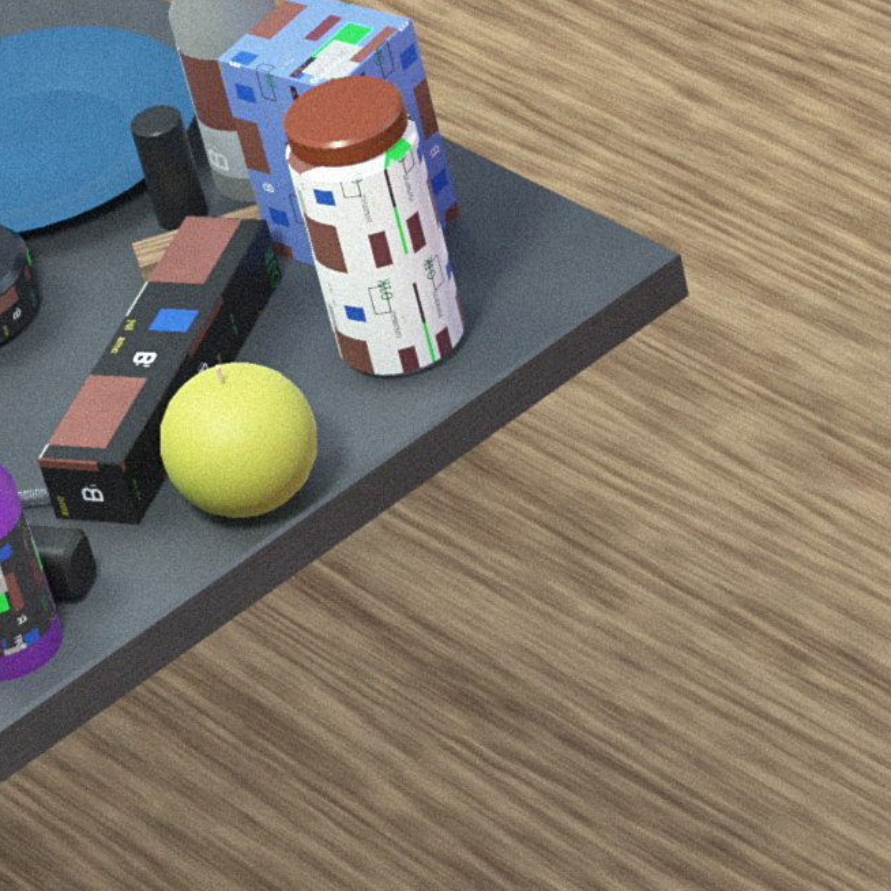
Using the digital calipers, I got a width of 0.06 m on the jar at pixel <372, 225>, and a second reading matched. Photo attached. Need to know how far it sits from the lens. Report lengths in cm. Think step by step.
Physical size = 6.0 cm (as stated)
Edge pixels: (309, 241), (436, 210)
Size in the image = √((436 - 309)² + (241 - 210)²) = 131 px
Focal length ≈ 4990 px
Distance = focal length × physical size / size in the image = 4990 × 6.0 / 131 = 228.5 cm
